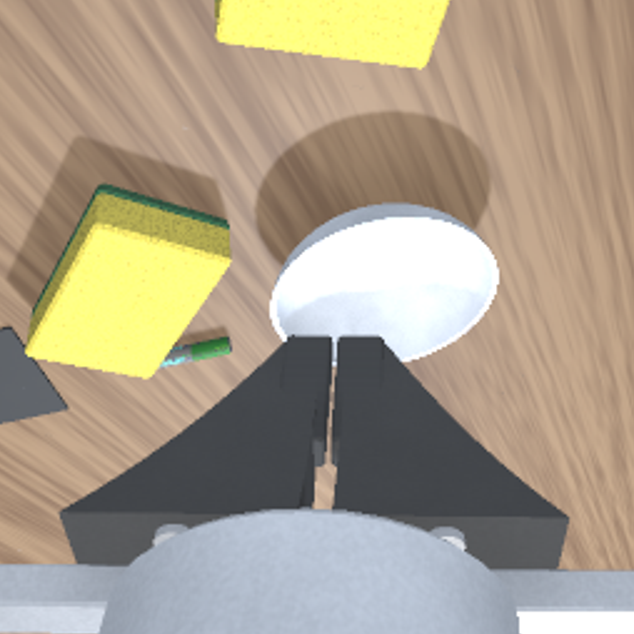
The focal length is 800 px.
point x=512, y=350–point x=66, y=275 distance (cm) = 29.9
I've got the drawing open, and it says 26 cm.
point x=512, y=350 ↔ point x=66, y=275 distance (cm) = 26
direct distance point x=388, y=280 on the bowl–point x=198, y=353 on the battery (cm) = 10.4
